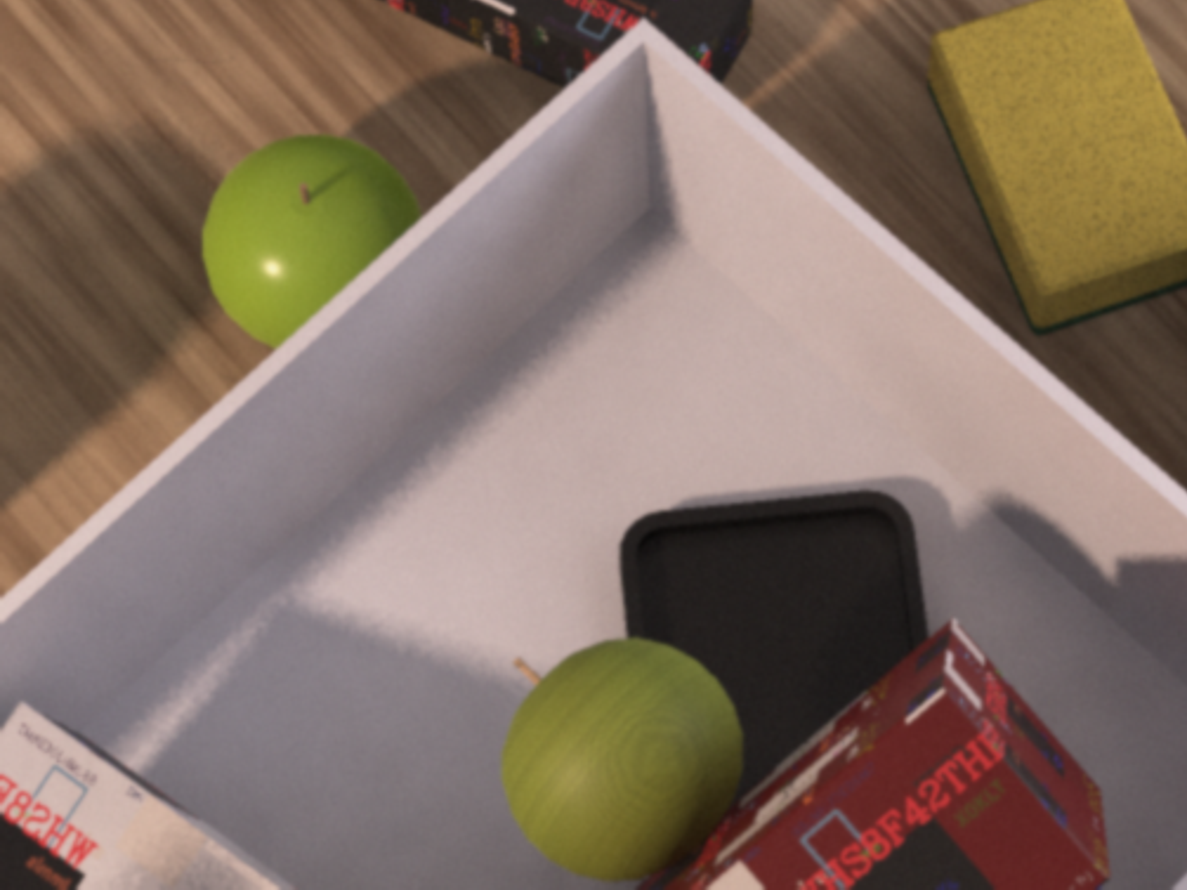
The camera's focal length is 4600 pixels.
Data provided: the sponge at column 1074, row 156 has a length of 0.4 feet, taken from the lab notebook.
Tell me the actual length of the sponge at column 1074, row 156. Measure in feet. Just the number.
0.4

